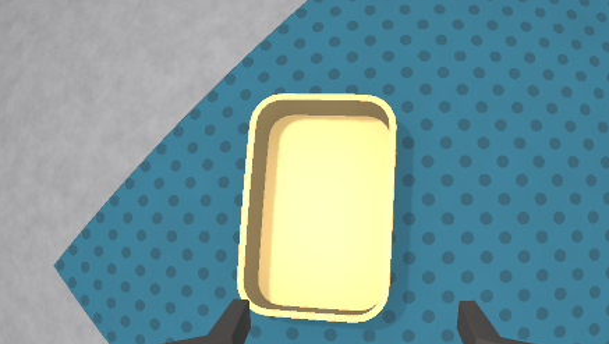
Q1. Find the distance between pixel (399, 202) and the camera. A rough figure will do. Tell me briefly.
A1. 39 centimetres from the camera.

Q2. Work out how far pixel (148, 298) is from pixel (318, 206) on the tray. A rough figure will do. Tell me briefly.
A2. It comes to 17 centimetres.

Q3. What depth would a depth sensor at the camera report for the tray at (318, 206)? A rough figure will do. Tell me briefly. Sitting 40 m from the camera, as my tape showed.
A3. That 40 m doesn't fit this picture. I'd estimate 40 centimetres.

